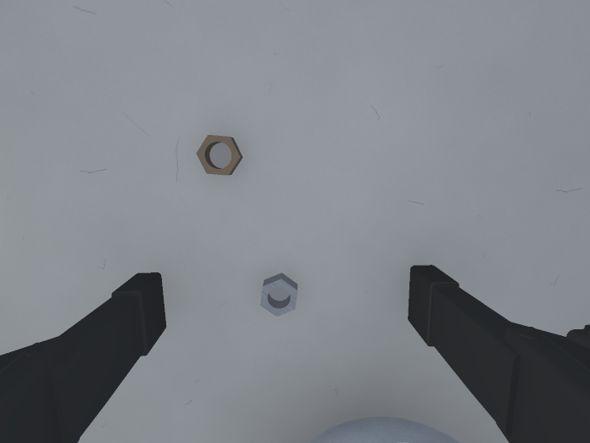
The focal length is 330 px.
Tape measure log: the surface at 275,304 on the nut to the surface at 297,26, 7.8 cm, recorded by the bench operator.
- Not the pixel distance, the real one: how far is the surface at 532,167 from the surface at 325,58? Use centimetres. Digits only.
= 6.7
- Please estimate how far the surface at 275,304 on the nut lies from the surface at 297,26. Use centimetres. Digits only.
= 7.8
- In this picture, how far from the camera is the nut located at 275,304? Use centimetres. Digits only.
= 9.9
